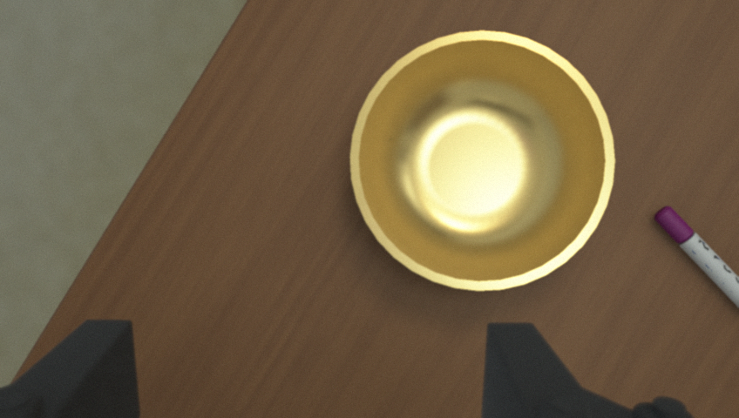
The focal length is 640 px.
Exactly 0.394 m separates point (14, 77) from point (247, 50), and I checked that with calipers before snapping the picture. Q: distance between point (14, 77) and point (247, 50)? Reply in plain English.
I get 0.394 m.
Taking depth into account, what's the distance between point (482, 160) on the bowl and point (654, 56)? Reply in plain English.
It comes to 0.077 m.
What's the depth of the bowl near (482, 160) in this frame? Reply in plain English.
0.245 m from the camera.
